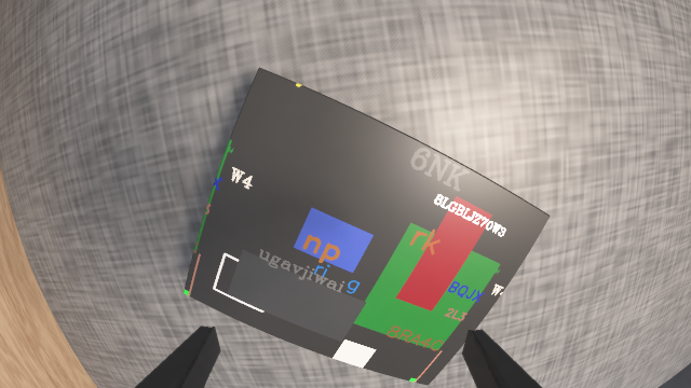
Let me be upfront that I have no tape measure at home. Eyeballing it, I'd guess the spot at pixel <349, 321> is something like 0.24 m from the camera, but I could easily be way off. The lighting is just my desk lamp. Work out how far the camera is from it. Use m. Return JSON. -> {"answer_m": 0.201}
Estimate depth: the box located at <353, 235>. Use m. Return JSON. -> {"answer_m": 0.184}
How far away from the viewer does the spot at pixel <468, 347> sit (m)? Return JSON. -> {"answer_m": 0.084}
